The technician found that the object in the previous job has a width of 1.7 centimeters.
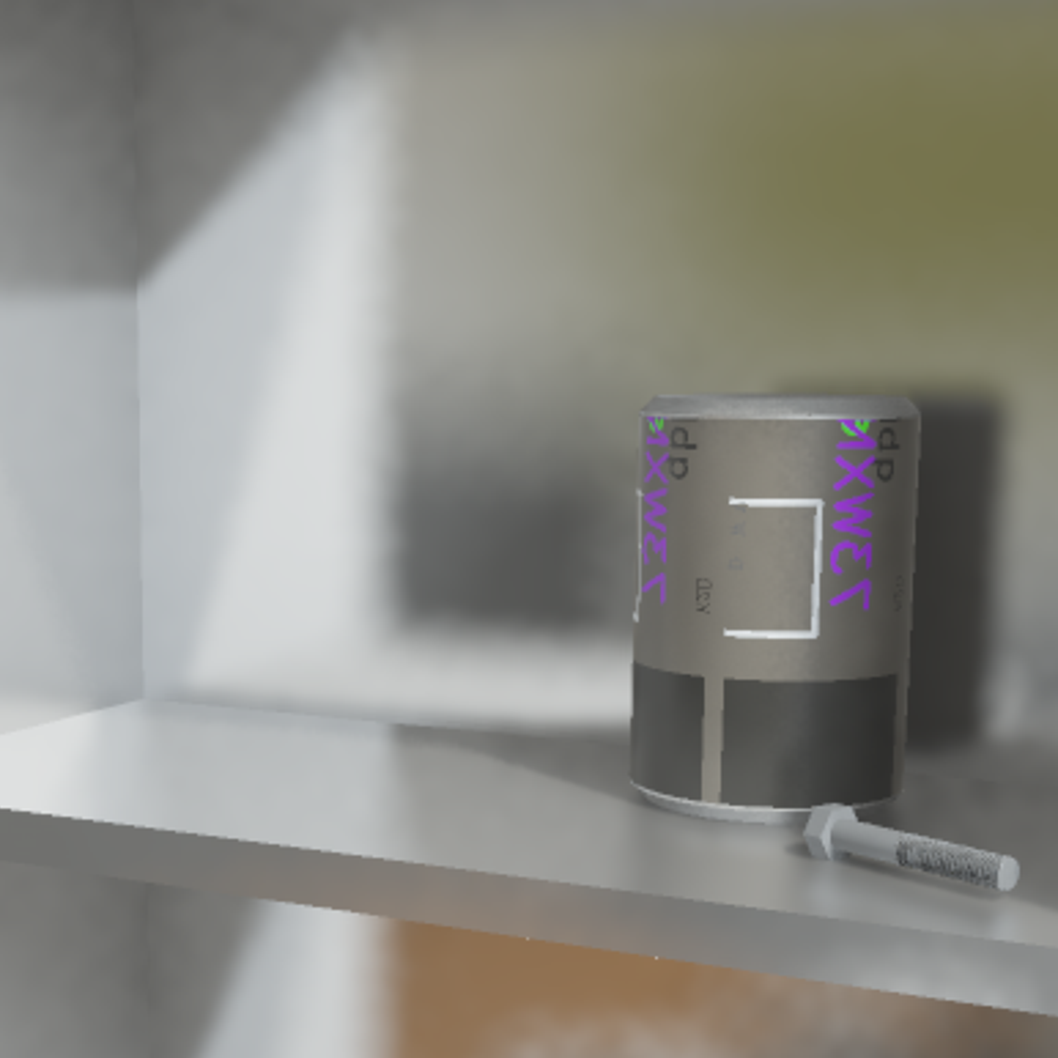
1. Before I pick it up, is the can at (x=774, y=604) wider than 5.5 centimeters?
yes
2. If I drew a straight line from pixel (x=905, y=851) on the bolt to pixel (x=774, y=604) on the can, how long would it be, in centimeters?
7.9
